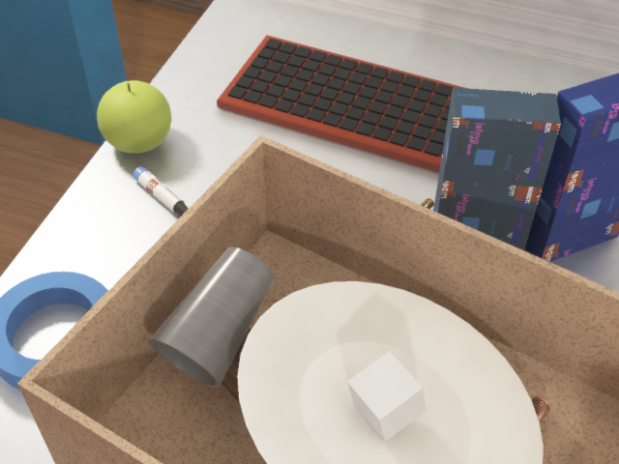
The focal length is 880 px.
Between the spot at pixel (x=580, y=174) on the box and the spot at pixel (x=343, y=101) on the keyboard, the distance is 12 inches.
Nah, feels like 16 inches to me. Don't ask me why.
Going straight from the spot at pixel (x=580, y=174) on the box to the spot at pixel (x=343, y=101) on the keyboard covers 12 inches.
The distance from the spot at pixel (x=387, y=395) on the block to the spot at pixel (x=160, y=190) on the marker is 14.3 inches.
